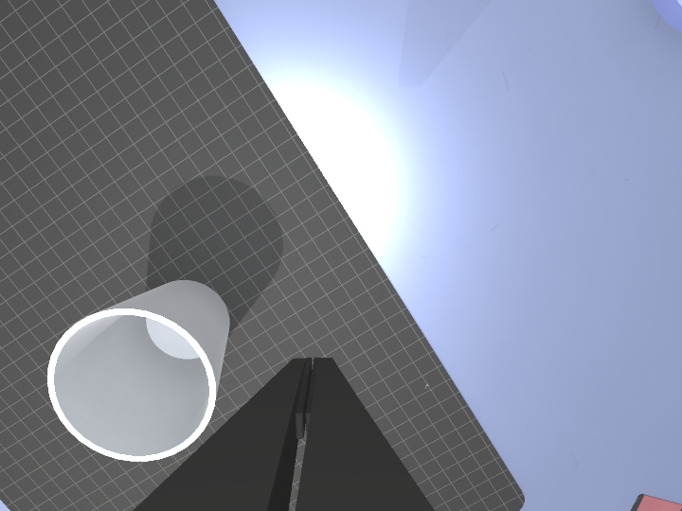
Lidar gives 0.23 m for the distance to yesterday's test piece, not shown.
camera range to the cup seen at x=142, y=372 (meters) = 0.3
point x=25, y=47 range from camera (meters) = 0.28
